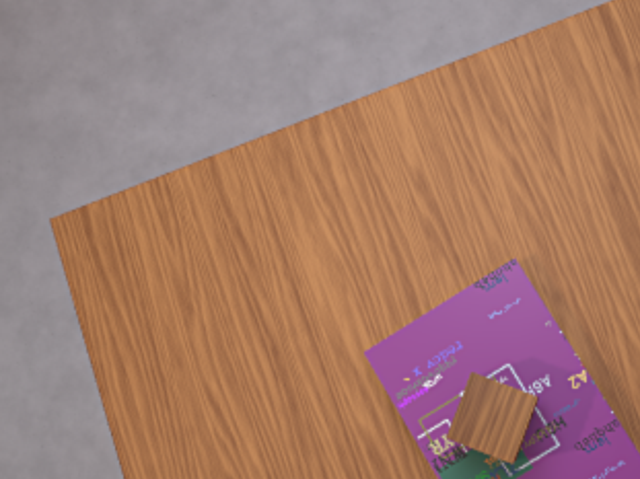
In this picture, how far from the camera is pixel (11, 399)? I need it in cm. 159.1cm
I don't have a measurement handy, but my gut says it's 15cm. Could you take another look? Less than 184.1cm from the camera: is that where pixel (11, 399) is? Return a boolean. true
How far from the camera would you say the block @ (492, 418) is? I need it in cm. 43.5cm
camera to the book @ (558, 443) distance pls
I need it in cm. 45.9cm
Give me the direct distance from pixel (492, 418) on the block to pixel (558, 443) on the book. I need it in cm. 6cm
